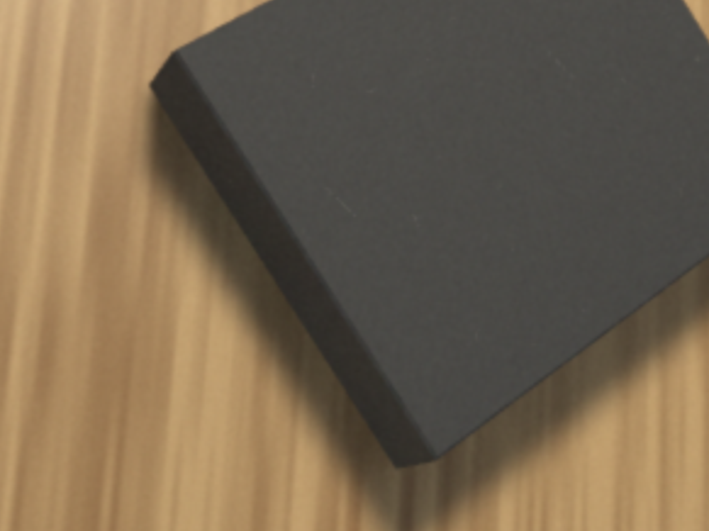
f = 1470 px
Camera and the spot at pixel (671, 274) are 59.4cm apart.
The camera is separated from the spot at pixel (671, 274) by 59.4cm.
